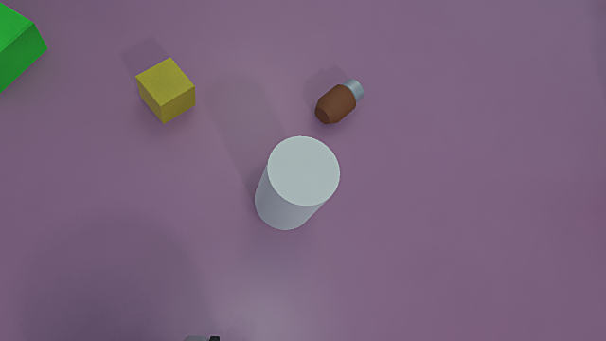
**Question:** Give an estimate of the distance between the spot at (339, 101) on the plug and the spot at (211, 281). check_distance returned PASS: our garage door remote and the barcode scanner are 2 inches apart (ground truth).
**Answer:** 6 inches

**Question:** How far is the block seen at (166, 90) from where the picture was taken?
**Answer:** 10 inches

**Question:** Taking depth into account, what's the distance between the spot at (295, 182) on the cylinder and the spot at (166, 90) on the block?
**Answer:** 4 inches

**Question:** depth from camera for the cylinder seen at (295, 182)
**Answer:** 9 inches

